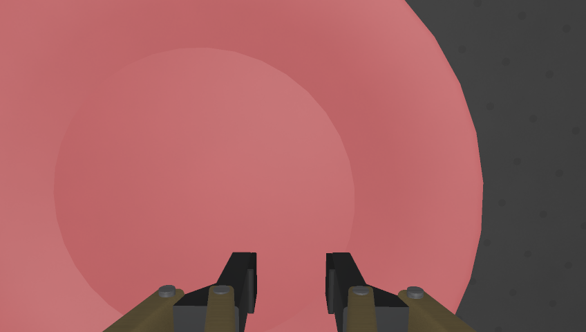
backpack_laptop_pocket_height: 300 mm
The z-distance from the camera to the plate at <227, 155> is 216 mm.
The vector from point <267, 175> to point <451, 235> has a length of 87 mm.
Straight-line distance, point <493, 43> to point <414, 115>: 51 mm.
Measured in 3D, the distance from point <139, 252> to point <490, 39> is 192 mm.
